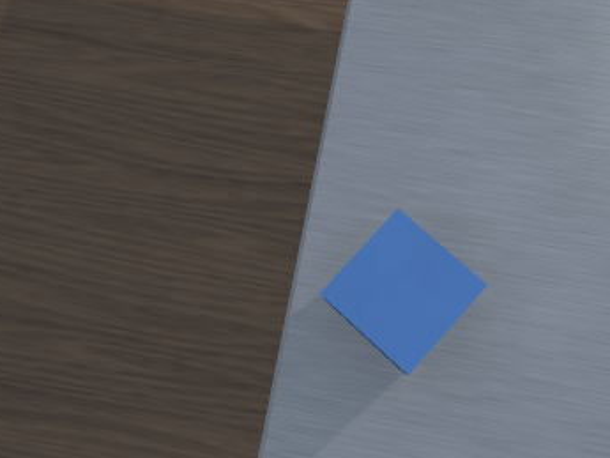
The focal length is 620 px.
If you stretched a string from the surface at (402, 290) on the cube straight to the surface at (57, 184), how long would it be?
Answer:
1007 millimetres.
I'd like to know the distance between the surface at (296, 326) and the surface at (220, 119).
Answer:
886 millimetres.
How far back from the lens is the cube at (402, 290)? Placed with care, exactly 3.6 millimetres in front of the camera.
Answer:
Roughly 201 millimetres. The 3.6 millimetres figure must have the wrong number or unit.
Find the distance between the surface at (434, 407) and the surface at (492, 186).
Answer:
90 millimetres.
